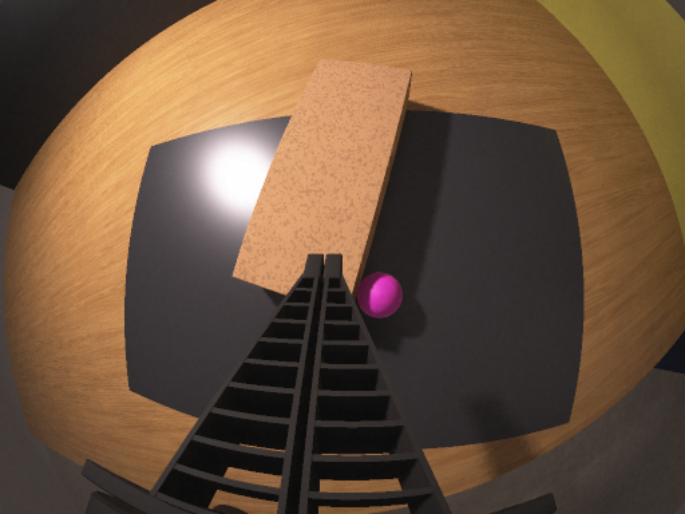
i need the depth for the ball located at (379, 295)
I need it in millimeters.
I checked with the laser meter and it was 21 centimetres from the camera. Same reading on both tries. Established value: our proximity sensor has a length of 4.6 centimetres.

Depth: 210 mm.

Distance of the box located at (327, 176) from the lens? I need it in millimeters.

The depth is 218 mm.

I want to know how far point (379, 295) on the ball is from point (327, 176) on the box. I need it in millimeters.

108 mm

